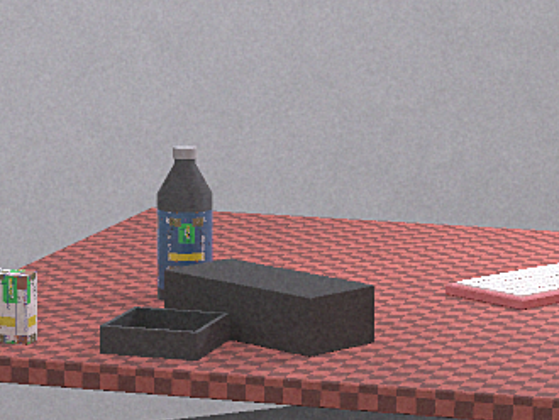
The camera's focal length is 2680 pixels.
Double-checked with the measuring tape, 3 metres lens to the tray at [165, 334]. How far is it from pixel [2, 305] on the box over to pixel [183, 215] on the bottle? 0.32 metres
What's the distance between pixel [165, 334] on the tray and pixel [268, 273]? 0.2 metres
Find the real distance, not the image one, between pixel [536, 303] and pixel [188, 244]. 0.43 metres
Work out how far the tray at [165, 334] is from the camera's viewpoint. 3 metres
